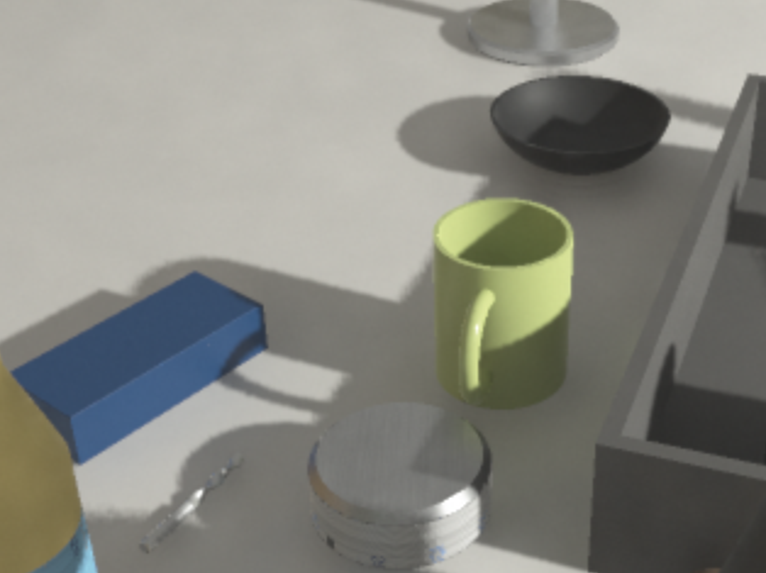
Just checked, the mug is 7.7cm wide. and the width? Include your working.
Physical size: about 7.7 cm, as given
So the width is 7.7 cm.
